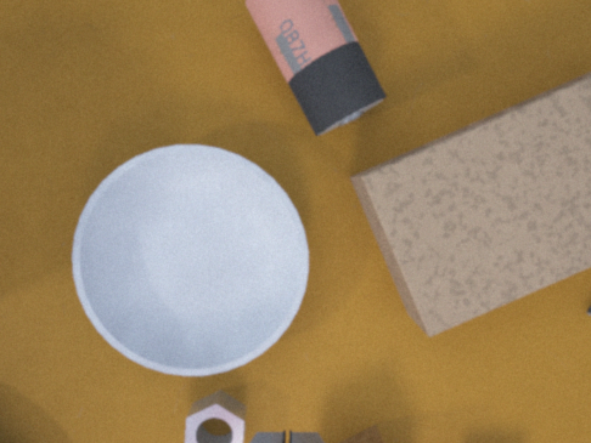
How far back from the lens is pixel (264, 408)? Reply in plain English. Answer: 212 millimetres from the camera.
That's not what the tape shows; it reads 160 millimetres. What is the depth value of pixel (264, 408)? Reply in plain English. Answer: That's 160 millimetres.
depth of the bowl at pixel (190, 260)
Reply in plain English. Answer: The camera is 151 millimetres from the bowl at pixel (190, 260).
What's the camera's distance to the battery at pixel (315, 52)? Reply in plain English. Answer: 125 millimetres from the camera.
